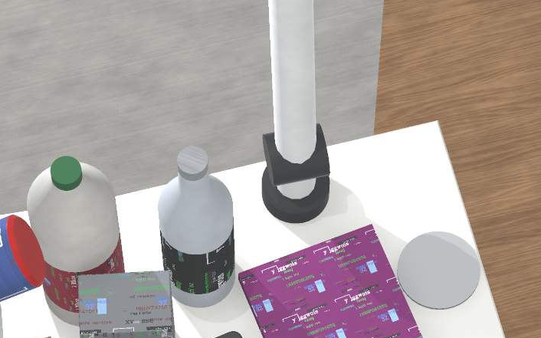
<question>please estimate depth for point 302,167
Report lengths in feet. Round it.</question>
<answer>10</answer>
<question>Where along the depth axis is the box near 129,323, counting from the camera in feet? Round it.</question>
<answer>9</answer>
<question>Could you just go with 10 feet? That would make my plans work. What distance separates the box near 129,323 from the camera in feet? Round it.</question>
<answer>9</answer>
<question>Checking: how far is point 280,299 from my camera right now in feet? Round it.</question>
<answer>10</answer>
